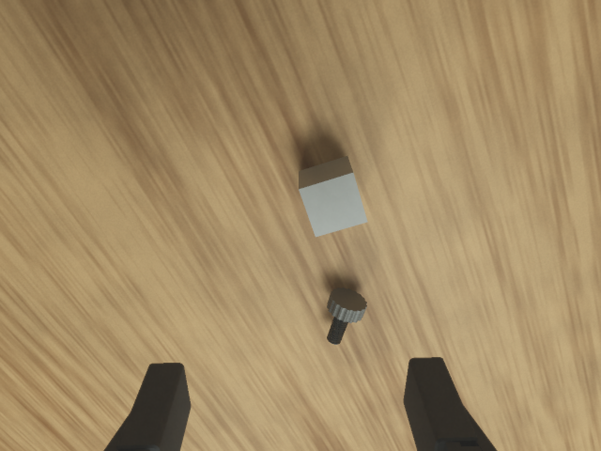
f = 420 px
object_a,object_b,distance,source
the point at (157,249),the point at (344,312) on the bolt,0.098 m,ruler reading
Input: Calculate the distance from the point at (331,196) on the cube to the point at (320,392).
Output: 0.138 m
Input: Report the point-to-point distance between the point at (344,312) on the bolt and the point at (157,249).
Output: 0.098 m
